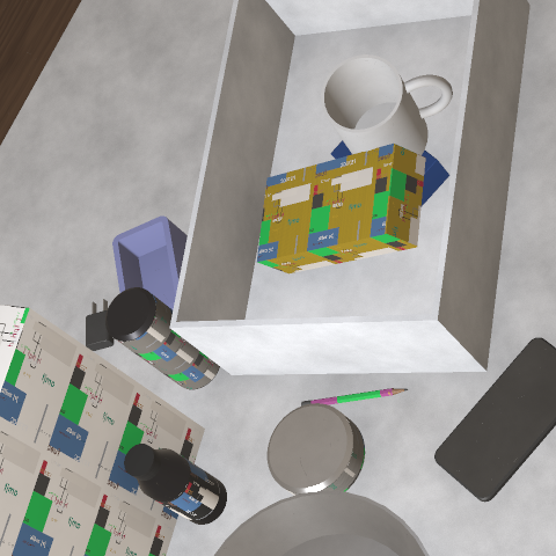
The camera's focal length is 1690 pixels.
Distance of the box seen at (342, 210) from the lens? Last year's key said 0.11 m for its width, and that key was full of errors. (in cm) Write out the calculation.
Actual size ≈ 9.5 cm
Edge pixels: (331, 160), (351, 259)
Apparent size = √((351 - 331)² + (259 - 160)²) = 101 px
Distance from the camera = focal length × actual size / apparent size = 1690 × 9.5 / 101 = 159.0 cm
